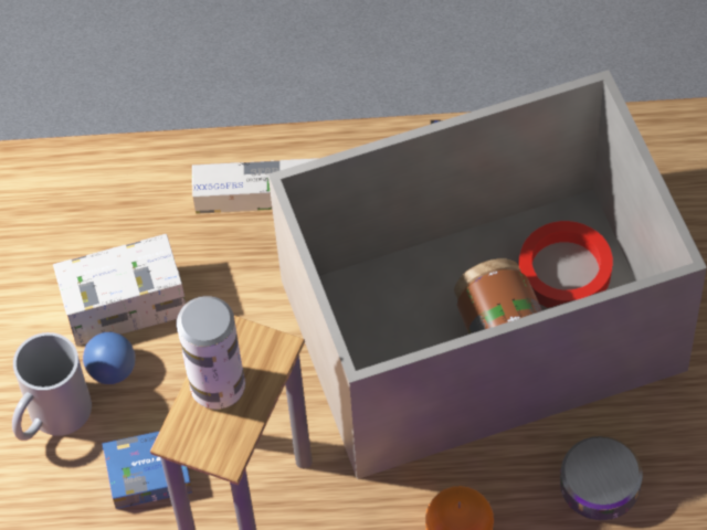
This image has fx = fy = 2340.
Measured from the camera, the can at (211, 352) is 7.1 feet away.
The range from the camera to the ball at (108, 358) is 8.2 feet.
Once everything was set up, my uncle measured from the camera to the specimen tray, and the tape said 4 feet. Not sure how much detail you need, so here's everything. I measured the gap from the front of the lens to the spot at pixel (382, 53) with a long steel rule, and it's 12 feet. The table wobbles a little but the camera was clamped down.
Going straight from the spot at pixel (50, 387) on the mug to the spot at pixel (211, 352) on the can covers 1.1 feet.
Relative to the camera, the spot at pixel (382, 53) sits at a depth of 12 feet.
